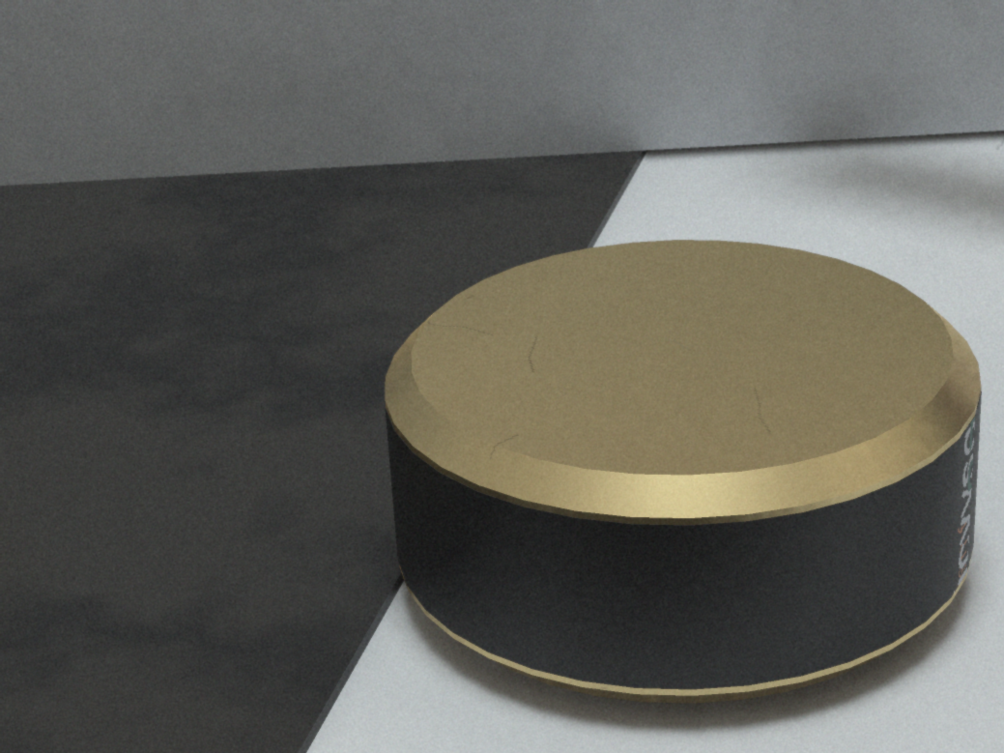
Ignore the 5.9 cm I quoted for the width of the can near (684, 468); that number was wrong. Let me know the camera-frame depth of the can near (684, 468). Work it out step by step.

Physical size ≈ 8.1 cm
Edges: (390, 471), (977, 471)
Apparent size = 977 - 390 = 587 px
Focal length ≈ 2250 px
Distance from the camera = focal length × physical size / apparent size = 2250 × 8.1 / 587 = 31.0 cm
